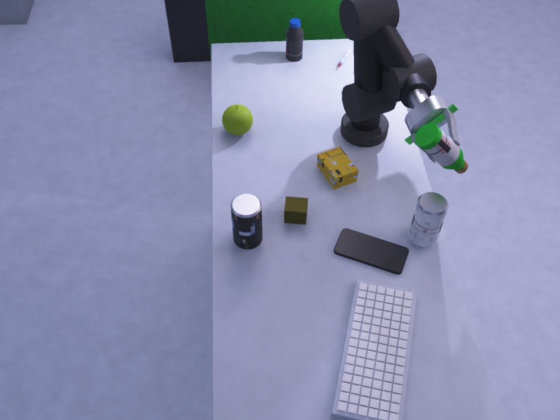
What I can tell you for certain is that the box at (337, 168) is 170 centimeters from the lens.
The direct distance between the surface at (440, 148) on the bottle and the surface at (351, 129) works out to 42.2 centimeters.
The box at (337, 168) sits 170 centimeters from the camera.
